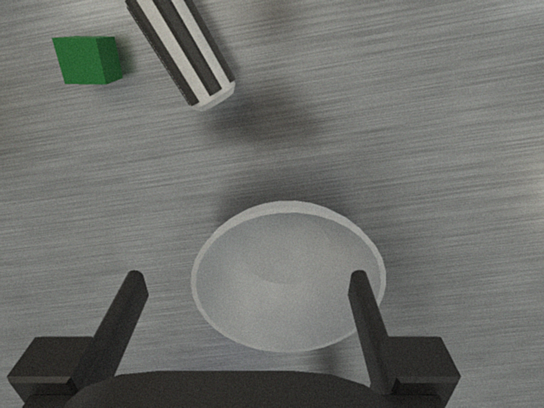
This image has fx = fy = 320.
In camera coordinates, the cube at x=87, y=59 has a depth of 149mm.
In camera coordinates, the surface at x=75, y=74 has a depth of 152mm.
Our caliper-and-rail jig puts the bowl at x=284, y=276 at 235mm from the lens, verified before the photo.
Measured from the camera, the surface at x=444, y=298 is 250mm away.
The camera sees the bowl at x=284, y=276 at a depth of 235mm.
